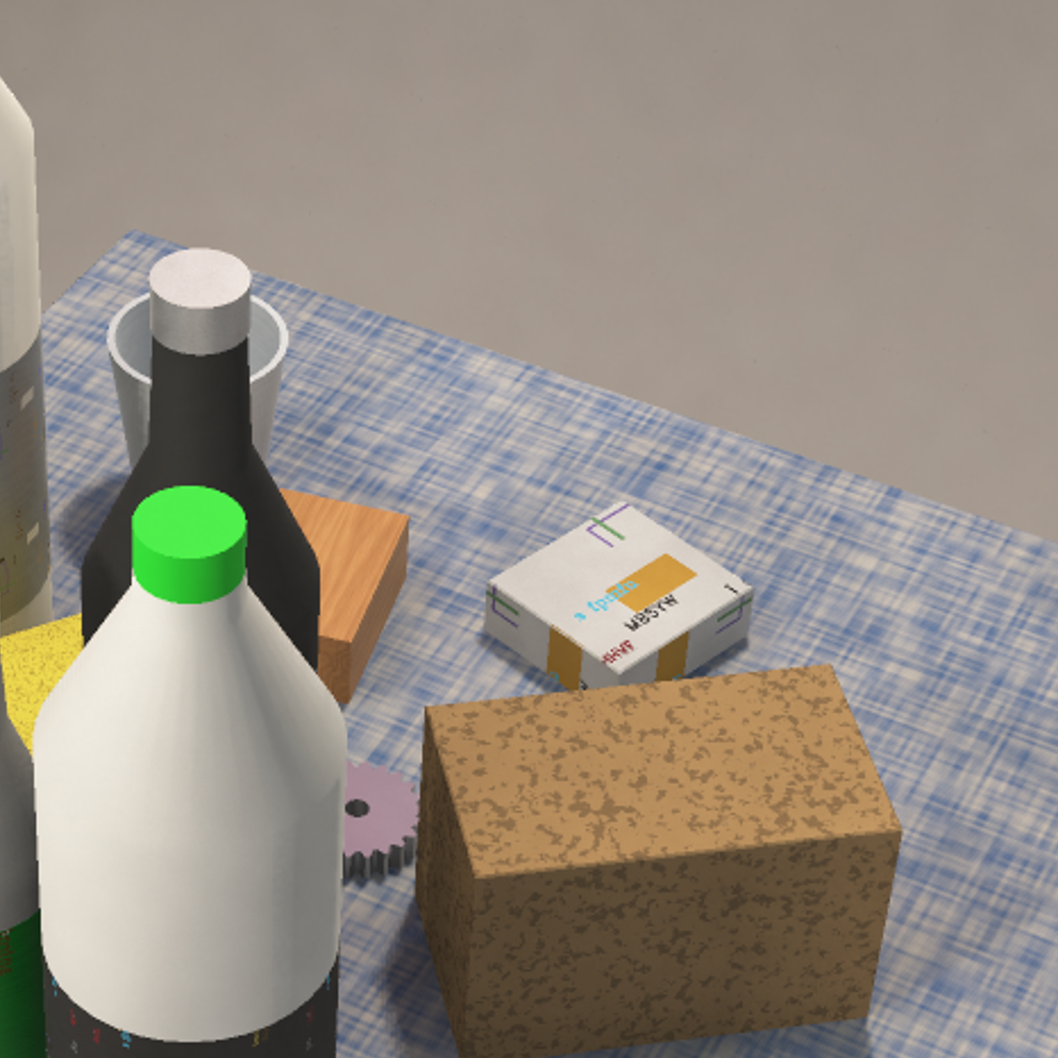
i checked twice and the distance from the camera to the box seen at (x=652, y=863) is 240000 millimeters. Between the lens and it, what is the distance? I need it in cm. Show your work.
240000 millimeters can't be right, so I'll go by the picture.
True span ≈ 17.5 cm
Opposite edges: (416, 890), (903, 831)
Apparent span = sqrt((903 - 416)^2 + (890 - 831)^2) = 491 px
Focal length ≈ 3360 px
Depth = focal length * true span / apparent span = 3360 * 17.5 / 491 = 119.8 cm
